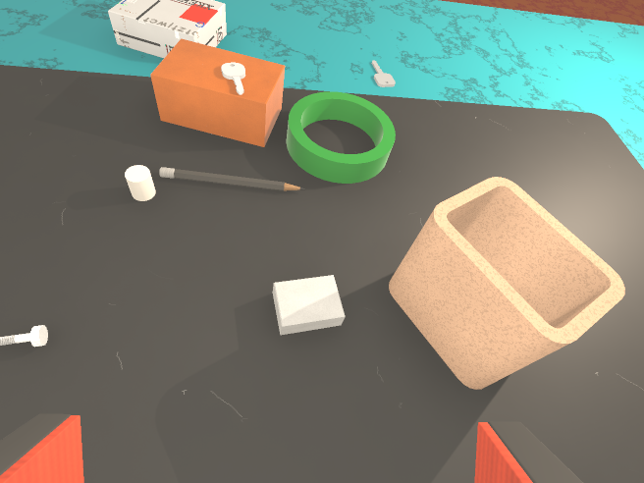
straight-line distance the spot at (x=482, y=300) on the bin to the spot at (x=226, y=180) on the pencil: 0.21 m
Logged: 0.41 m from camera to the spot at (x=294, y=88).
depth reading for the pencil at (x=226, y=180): 0.31 m
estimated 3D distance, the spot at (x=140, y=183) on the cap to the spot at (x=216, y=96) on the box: 0.1 m
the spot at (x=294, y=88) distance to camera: 0.41 m
